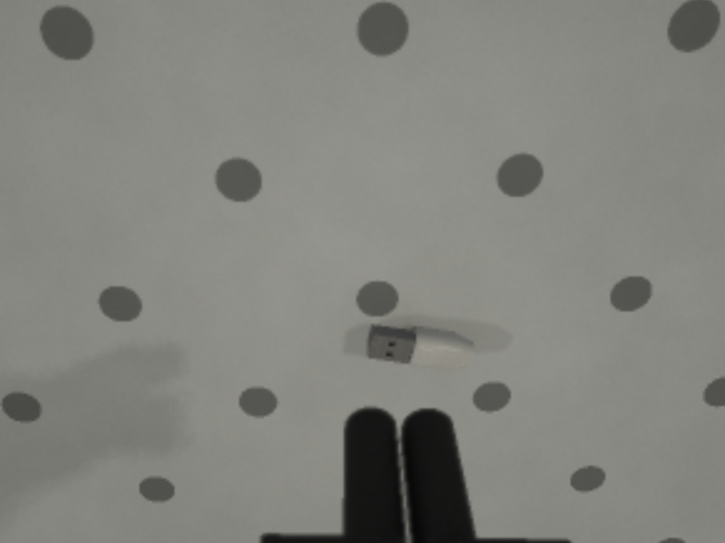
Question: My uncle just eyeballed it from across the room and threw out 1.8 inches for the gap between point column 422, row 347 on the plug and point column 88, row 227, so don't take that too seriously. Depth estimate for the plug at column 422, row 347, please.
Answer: Depth: 7.4 inches.

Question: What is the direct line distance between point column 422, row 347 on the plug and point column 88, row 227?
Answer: Roughly 3.8 inches in a straight line.

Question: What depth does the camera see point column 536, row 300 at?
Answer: Approximately 7.6 inches.

